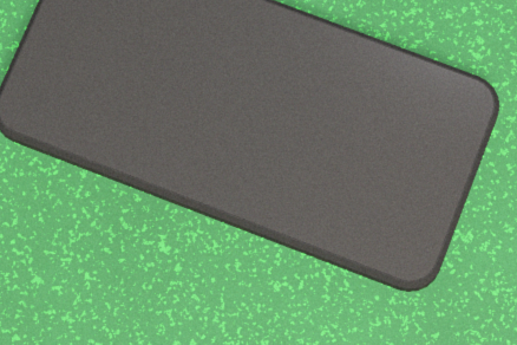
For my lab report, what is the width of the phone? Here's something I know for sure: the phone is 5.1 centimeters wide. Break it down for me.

Actual size ≈ 5.1 cm (your figure)
Answer: 5.1 cm
